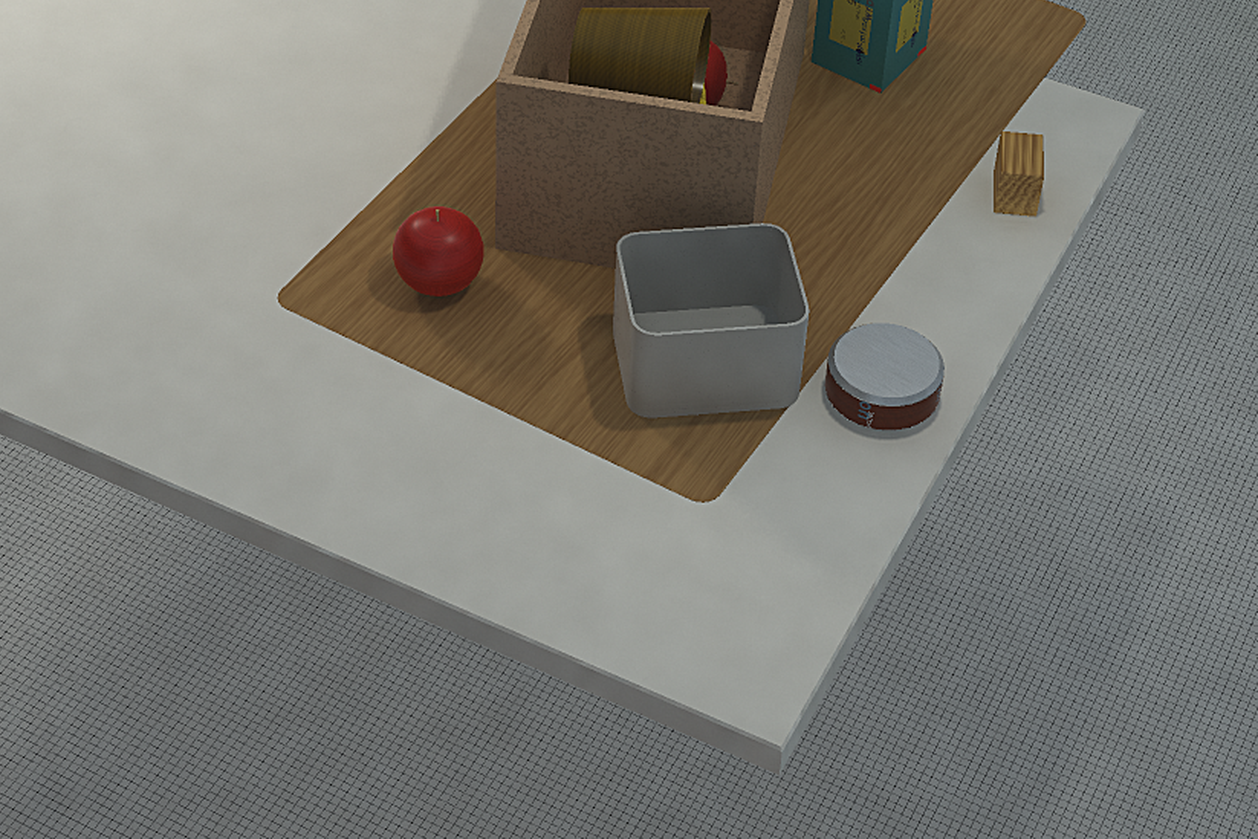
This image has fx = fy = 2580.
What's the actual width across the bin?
Looks like 0.14 metres.

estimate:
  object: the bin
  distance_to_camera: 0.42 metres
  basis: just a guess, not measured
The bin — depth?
It's 1.97 metres away.

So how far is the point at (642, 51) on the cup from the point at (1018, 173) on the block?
roughly 0.32 metres

